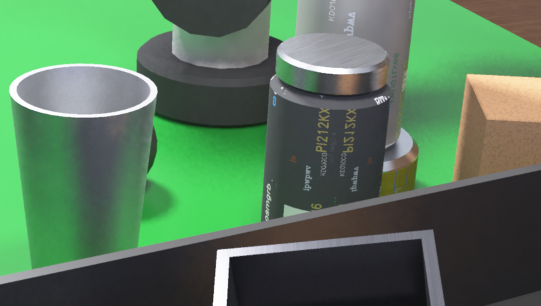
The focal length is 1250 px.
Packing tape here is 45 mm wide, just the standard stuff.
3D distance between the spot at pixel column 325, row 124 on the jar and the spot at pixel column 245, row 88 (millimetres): 202
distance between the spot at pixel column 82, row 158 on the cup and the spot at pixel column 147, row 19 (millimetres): 485
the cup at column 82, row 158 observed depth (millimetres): 558
